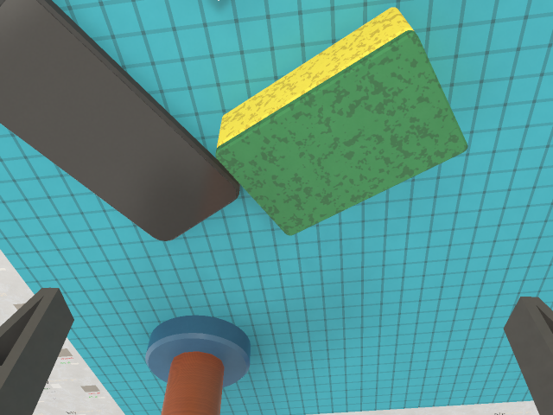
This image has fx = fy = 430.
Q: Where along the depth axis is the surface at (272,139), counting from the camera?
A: 21 centimetres
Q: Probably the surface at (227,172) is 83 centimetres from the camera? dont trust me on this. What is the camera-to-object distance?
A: 26 centimetres
